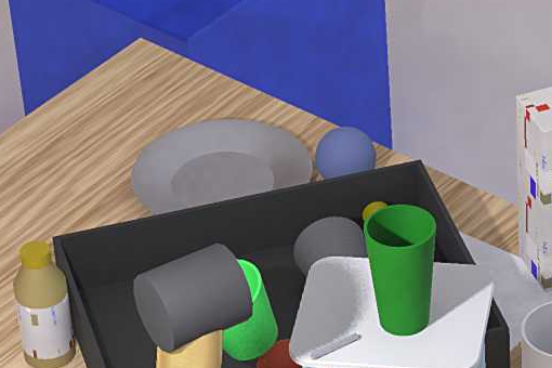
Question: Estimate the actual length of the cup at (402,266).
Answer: 0.4 ft

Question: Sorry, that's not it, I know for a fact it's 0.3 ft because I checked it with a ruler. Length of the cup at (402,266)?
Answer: 0.3 ft

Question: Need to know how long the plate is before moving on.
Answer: 0.5 ft

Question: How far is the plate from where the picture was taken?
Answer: 8.7 ft

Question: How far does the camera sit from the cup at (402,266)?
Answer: 7.1 ft

